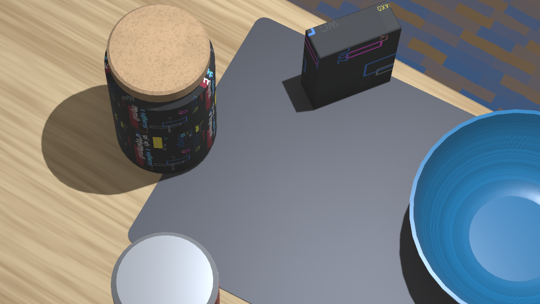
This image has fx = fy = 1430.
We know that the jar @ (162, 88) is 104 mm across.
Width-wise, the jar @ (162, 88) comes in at 104 mm.
